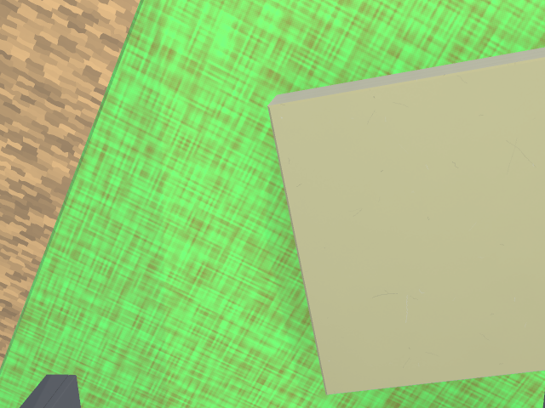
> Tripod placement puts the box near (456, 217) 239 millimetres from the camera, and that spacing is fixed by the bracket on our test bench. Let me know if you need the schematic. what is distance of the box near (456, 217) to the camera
Using the given value, 239 millimetres.
